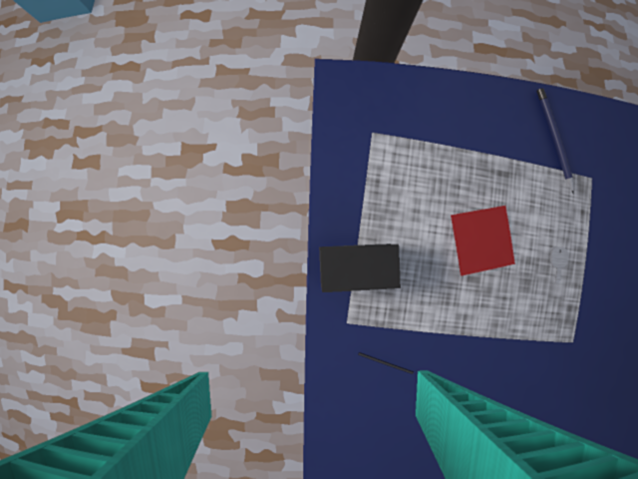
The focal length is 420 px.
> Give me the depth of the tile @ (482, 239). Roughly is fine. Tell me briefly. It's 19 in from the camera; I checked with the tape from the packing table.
19 in, as you mentioned.
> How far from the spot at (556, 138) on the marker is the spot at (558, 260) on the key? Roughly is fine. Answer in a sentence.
I get 6 in.
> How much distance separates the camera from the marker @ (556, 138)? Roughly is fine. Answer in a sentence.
The depth is 19 in.
